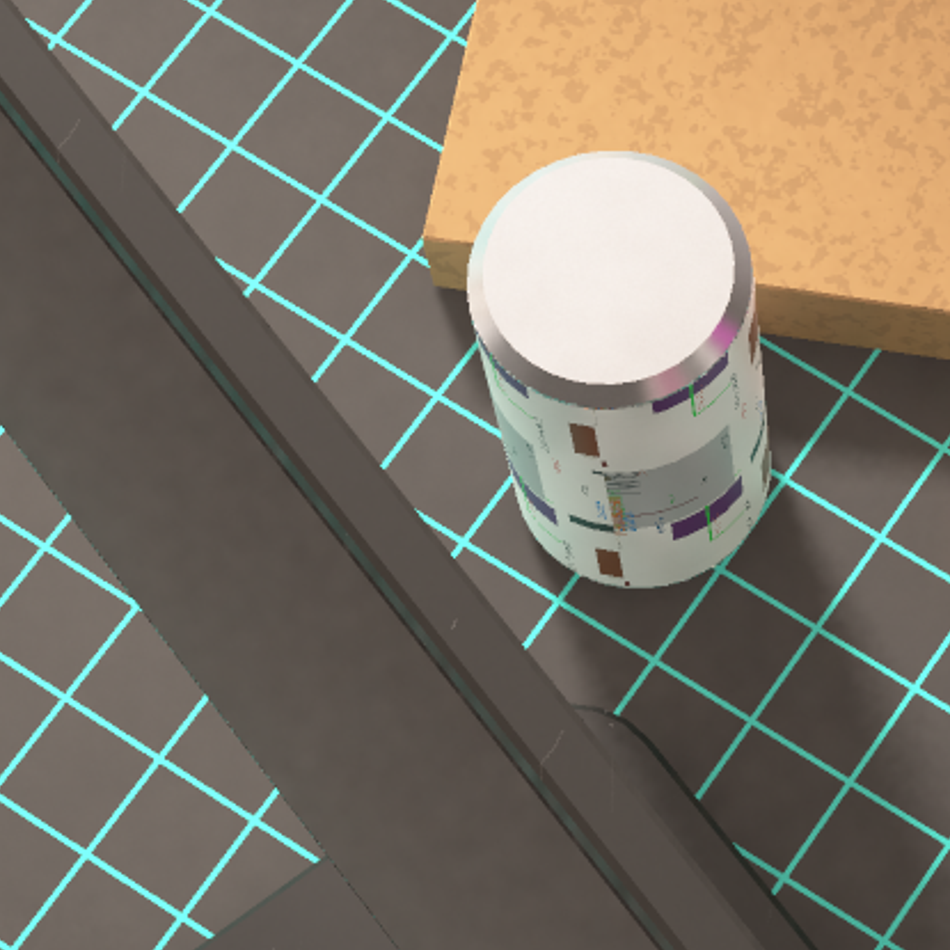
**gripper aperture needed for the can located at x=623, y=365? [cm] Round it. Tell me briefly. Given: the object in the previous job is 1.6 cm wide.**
Somewhere near 6 cm.

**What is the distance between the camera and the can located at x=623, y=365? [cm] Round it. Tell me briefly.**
Roughly 88 cm from the viewpoint.

